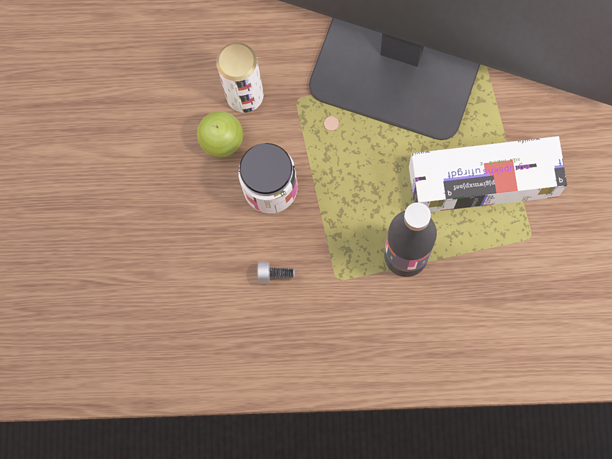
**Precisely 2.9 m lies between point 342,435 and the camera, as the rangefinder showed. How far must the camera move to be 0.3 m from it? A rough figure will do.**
2.6 m

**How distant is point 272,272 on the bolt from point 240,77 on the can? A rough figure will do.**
0.4 m

